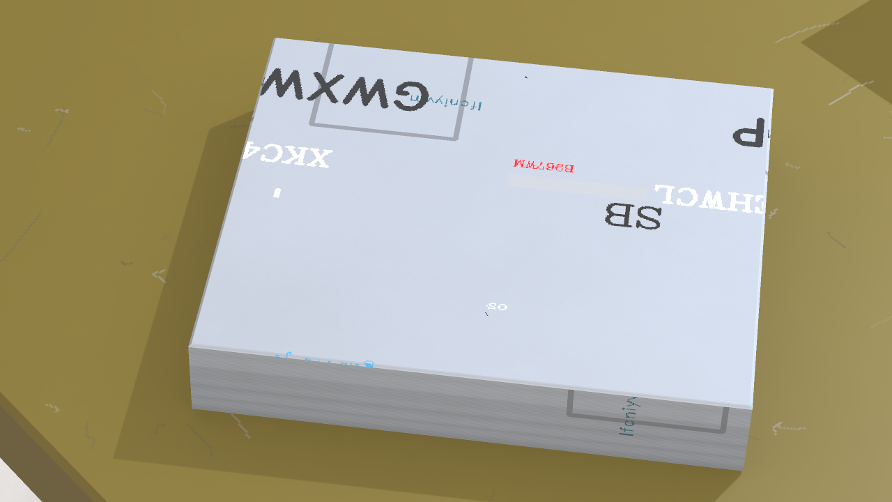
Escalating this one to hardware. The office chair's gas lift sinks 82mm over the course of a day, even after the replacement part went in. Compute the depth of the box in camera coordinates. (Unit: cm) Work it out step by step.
Physical size: about 15.5 cm
Edges: (223, 220), (760, 280)
Apparent size = sqrt((760 - 223)^2 + (280 - 220)^2) = 540 px
Focal length: about 2710 px
Distance = focal length * physical size / apparent size = 2710 * 15.5 / 540 = 77.8 cm
